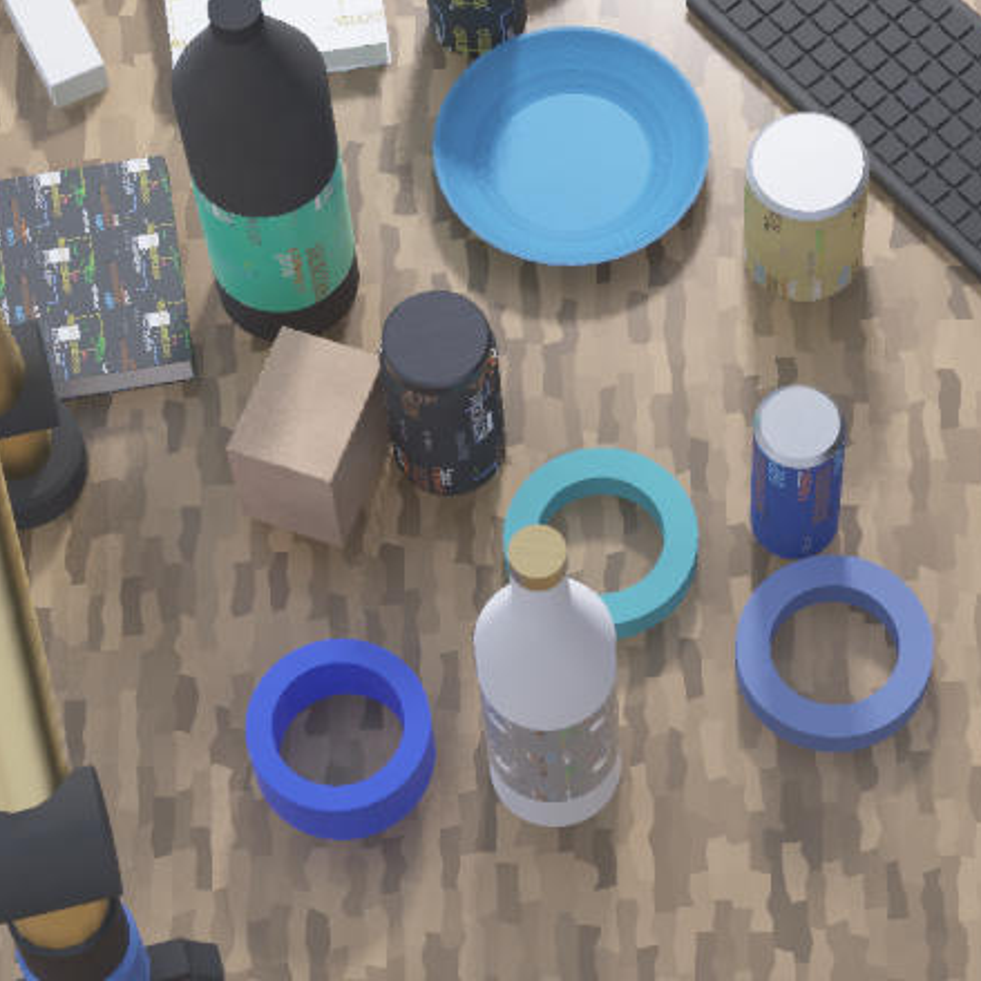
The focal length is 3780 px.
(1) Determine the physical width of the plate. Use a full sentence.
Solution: The width of the plate is 0.6 ft.
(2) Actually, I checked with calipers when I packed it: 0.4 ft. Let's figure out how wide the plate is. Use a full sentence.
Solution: In reality, the plate is 0.4 ft wide.
